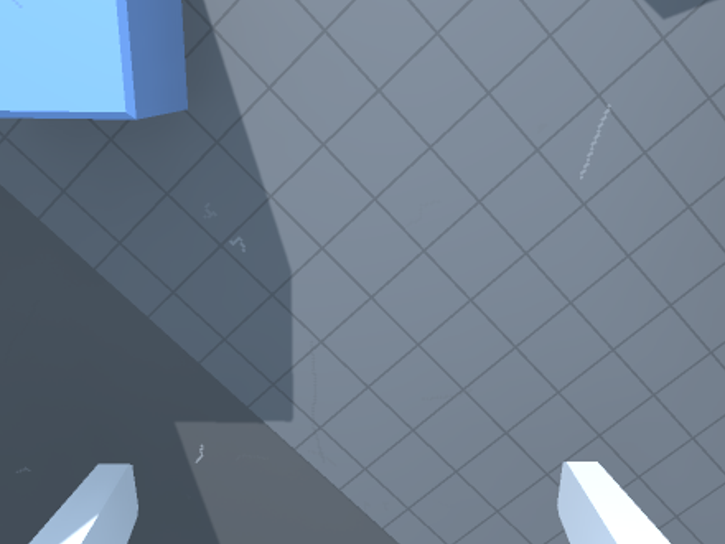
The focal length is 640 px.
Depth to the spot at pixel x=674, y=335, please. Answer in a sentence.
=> The depth of the spot at pixel x=674, y=335 is 12.5cm.
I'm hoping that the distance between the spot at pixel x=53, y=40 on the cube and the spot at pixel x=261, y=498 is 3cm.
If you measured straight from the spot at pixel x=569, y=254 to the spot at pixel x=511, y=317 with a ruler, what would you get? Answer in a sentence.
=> Measured in 3D, the distance from the spot at pixel x=569, y=254 to the spot at pixel x=511, y=317 is 1.6cm.
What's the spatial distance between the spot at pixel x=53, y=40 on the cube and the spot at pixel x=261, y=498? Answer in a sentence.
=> The 3D distance between the spot at pixel x=53, y=40 on the cube and the spot at pixel x=261, y=498 comes to 9.6cm.
